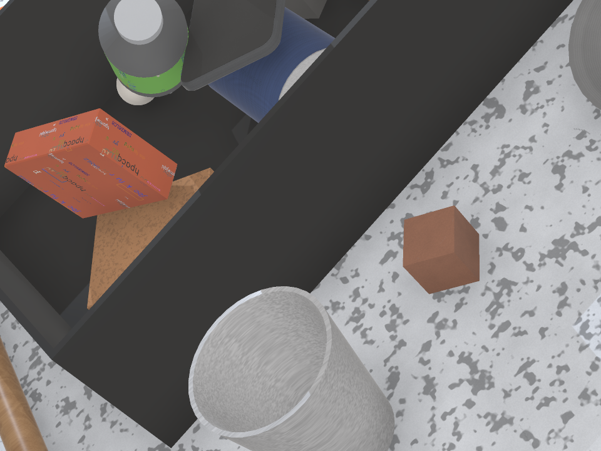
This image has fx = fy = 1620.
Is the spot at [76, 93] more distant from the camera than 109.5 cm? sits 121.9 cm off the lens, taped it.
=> yes
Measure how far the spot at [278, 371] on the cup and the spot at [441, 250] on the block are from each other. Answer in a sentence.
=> The straight-line distance between the spot at [278, 371] on the cup and the spot at [441, 250] on the block is 11.8 cm.
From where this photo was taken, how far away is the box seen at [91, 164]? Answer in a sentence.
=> In camera coordinates, the box seen at [91, 164] has a depth of 105.5 cm.
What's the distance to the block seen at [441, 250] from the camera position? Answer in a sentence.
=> The distance between the lens and the block seen at [441, 250] is 93.8 cm.
